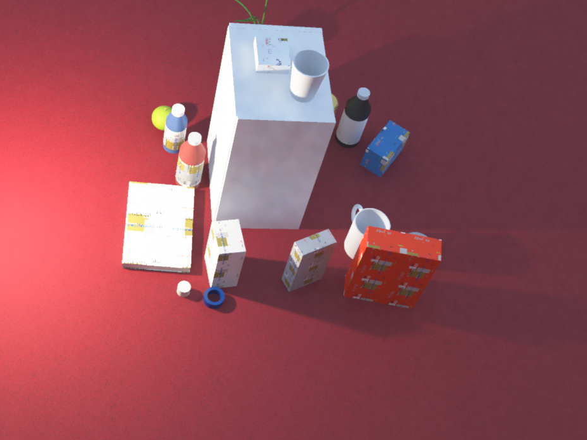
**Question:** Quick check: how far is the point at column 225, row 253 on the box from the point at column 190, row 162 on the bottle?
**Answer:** 0.9 ft

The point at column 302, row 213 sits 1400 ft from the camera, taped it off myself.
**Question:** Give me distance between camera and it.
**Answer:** That 1400 ft doesn't fit this picture. I'd estimate 7.8 ft.

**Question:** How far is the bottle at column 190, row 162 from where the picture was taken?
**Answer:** 7.7 ft

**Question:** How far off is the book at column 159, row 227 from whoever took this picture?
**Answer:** 7.7 ft

